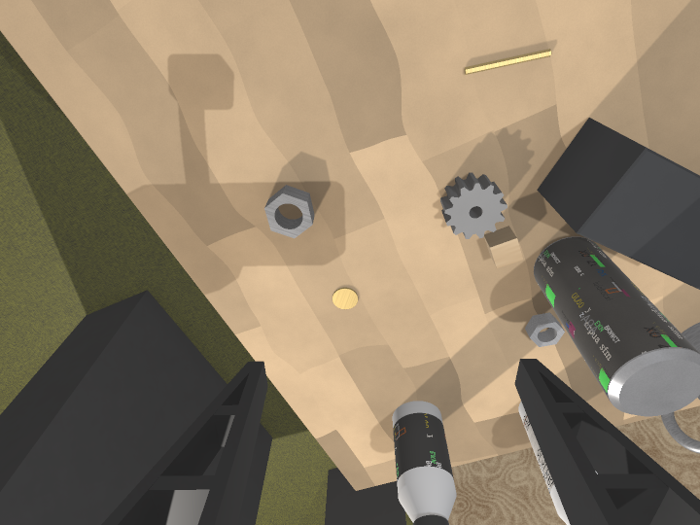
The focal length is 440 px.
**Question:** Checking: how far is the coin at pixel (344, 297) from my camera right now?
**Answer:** 37.6 centimeters

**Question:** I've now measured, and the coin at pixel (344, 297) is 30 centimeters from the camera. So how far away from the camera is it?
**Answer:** 30 centimeters

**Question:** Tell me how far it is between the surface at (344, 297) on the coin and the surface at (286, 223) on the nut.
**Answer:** 6.9 centimeters

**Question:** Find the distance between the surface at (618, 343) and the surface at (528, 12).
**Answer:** 16.2 centimeters

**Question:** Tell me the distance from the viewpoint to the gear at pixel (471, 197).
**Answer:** 24.3 centimeters

